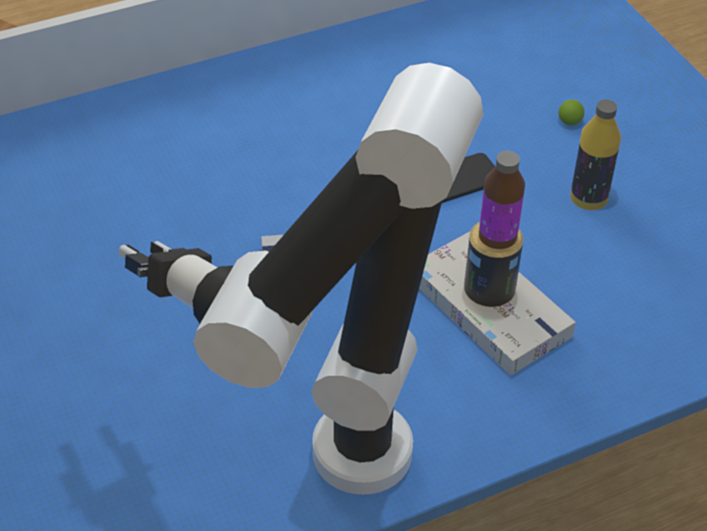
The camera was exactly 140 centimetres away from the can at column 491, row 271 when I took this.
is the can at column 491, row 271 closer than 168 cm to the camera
Yes
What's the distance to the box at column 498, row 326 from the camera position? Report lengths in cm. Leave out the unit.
143
